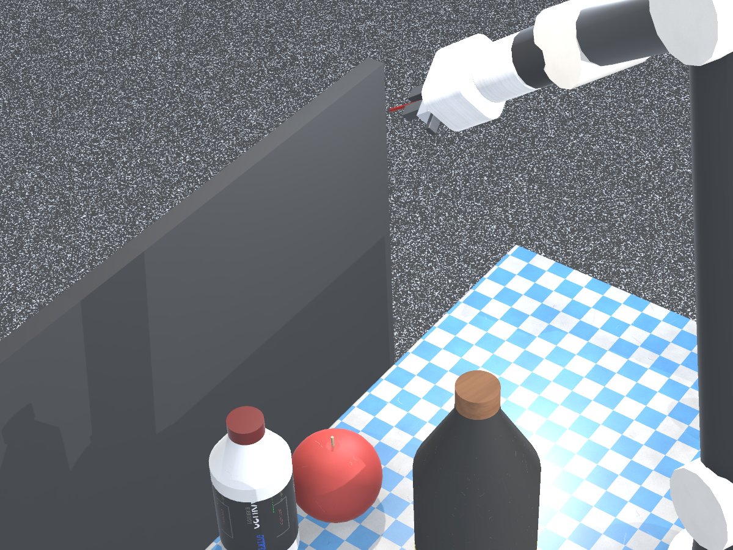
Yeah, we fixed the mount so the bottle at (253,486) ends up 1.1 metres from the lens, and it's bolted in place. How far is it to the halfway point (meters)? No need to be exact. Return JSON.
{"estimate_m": 0.55}

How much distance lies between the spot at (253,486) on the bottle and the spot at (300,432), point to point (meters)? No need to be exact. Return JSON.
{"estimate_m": 0.46}

